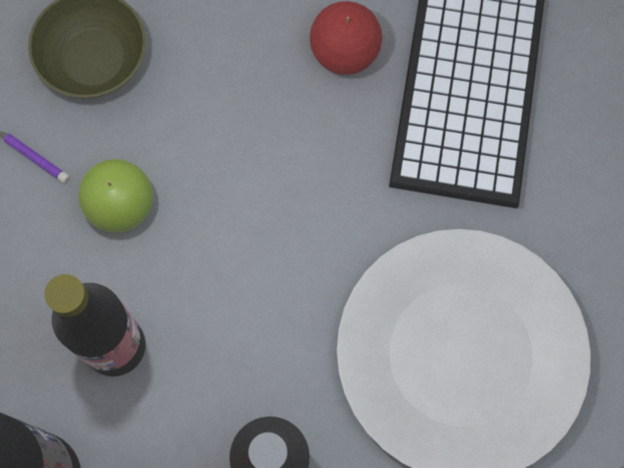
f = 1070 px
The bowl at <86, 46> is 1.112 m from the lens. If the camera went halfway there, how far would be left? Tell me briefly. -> Going by the figure you gave, it's 0.556 m.
